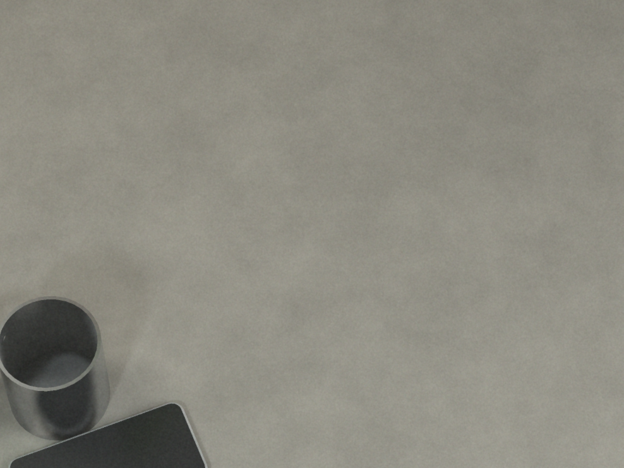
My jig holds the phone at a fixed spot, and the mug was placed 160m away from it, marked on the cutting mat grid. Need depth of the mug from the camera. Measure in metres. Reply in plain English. Roughly 1.5m. The 160m figure must have the wrong number or unit.
